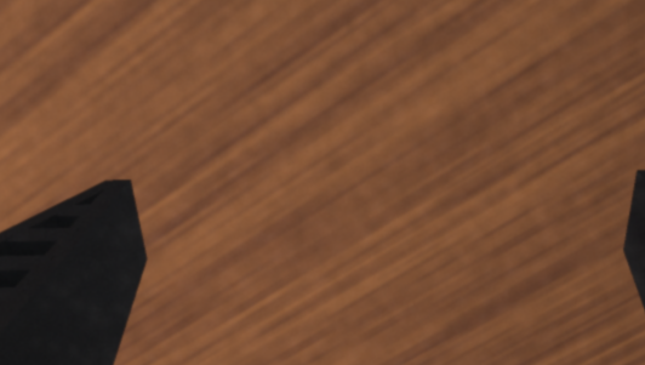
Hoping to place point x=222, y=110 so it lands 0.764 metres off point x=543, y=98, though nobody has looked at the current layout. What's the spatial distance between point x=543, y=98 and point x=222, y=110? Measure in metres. Around 0.09 metres.
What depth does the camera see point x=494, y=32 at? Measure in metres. Around 0.194 metres.
